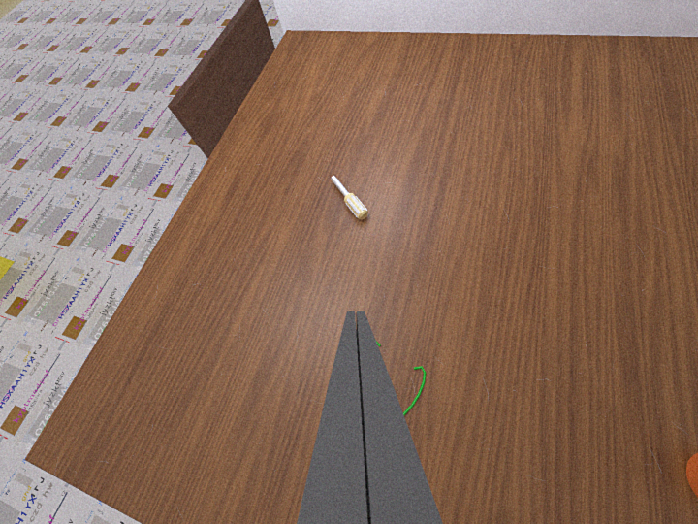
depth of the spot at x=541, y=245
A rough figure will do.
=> Its depth is about 44 cm.
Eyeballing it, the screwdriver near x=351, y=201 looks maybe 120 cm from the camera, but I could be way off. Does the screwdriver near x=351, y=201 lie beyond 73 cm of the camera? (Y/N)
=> N
